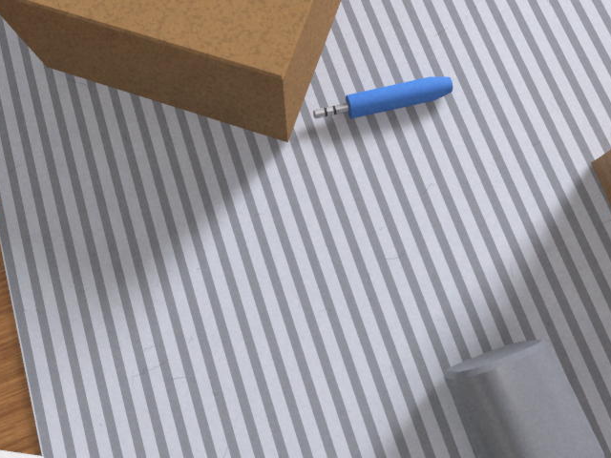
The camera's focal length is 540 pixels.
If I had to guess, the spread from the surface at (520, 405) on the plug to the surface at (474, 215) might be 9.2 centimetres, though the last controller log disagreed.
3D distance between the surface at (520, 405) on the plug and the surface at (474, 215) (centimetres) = 7.4
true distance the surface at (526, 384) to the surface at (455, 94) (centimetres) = 11.4
